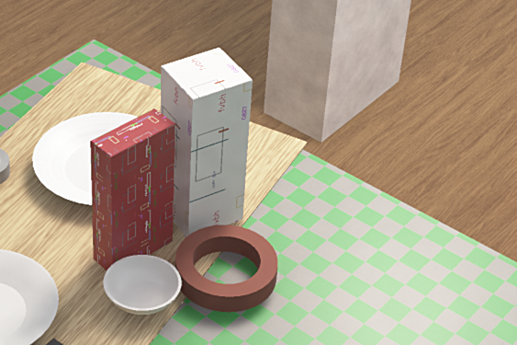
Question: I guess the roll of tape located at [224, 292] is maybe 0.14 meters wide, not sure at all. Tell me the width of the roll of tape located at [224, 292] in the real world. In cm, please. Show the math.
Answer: Distance ≈ 143.2 cm
Edge pixels: (175, 268), (276, 268)
Size in the image = 276 − 175 = 101 px
Focal length ≈ 1290 px
Actual size = distance × size in the image / focal length = 143.2 × 101 / 1290 = 11.2 cm
